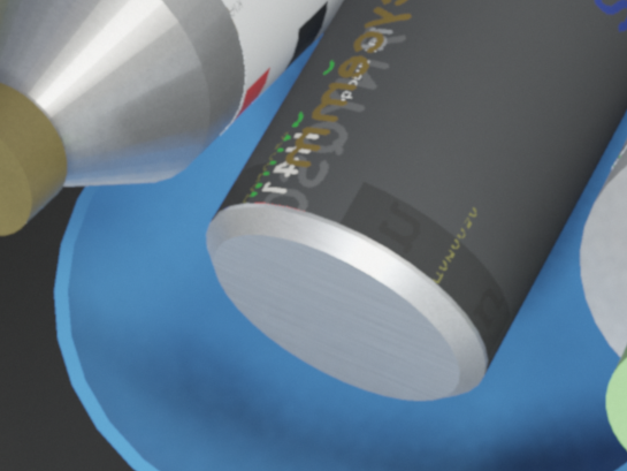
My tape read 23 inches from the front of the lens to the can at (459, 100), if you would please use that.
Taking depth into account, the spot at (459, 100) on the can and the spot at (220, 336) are 4.1 inches apart.
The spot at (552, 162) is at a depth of 23.4 inches.
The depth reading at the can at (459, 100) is 23 inches.
